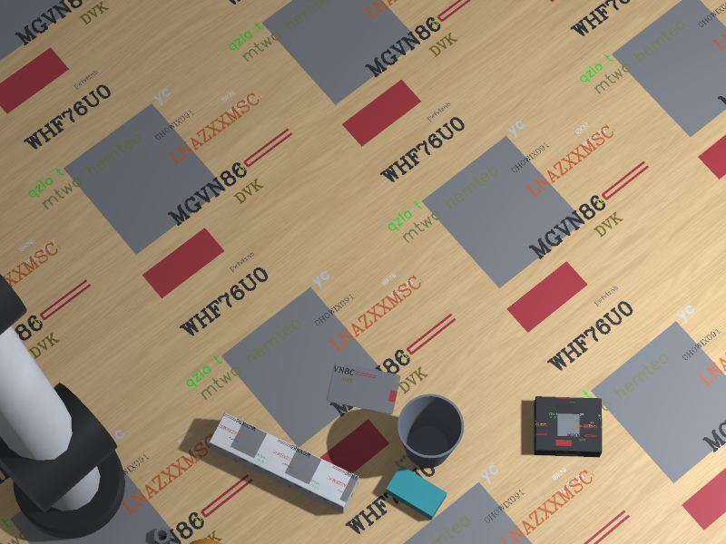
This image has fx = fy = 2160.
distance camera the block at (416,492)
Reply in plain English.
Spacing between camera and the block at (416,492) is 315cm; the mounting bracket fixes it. According to the information above, 315cm.
